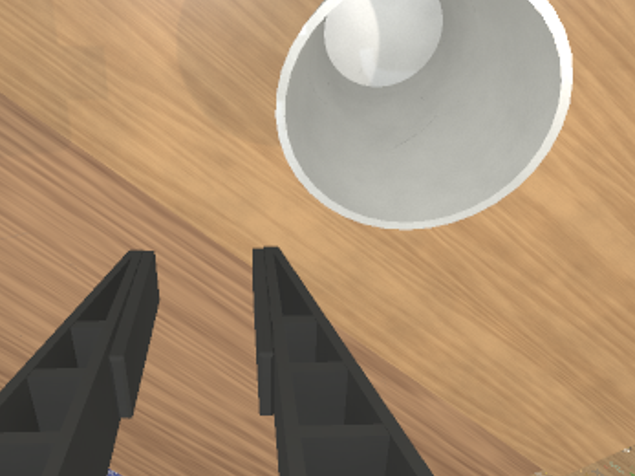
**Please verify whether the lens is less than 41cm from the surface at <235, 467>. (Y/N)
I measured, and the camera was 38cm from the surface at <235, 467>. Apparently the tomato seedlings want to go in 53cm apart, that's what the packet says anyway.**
Y

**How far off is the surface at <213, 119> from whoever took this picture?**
23.6cm

